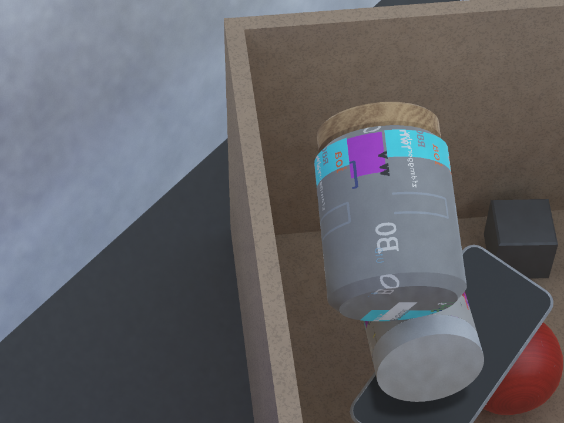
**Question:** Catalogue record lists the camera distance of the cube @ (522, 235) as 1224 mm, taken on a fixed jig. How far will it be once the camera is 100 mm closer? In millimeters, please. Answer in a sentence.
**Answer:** Going by the figure you gave, it's 1124 mm.

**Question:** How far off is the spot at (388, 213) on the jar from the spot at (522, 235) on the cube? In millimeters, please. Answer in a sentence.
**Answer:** It comes to 335 mm.

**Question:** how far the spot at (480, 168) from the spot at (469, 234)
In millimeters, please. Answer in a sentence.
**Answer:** It comes to 77 mm.

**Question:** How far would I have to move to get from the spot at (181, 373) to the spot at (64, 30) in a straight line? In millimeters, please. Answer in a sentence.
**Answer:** I get 339 mm.

